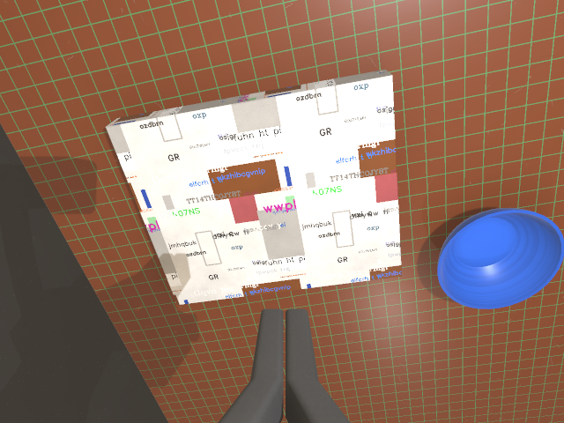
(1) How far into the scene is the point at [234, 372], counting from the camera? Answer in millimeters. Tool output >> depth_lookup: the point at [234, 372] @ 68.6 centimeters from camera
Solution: 686
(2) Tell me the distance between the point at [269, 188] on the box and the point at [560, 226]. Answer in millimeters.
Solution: 394
